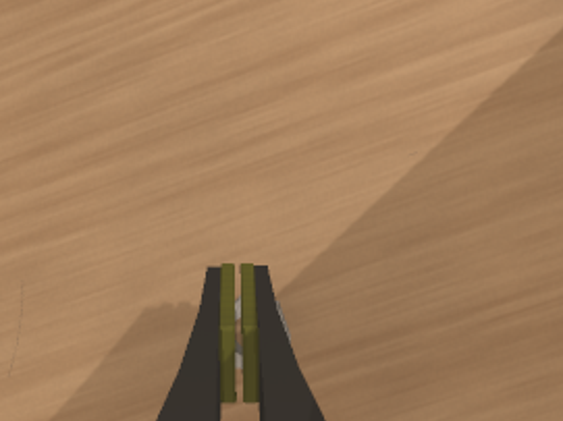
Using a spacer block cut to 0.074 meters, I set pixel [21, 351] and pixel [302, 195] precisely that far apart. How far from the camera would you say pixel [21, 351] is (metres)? That's 0.182 meters.
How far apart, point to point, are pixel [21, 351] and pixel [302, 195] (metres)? It's 0.074 meters.
